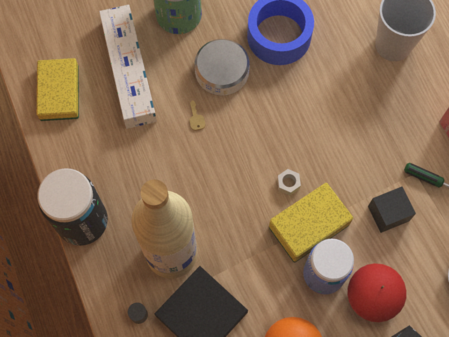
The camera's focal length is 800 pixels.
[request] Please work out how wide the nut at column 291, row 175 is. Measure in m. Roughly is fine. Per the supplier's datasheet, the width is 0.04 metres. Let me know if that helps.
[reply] 0.04 metres
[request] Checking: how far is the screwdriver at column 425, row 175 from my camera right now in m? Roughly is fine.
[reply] 1.32 metres.
